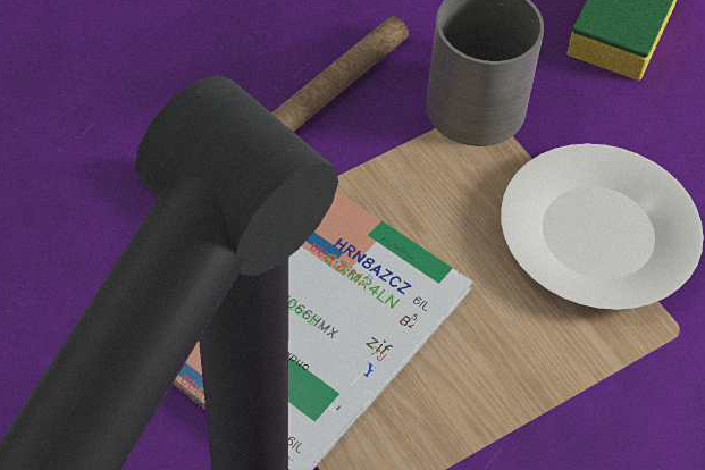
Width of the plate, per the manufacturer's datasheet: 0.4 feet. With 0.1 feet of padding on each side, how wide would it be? It works out to 0.6 feet.
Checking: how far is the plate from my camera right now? The camera is separated from the plate by 3 feet.
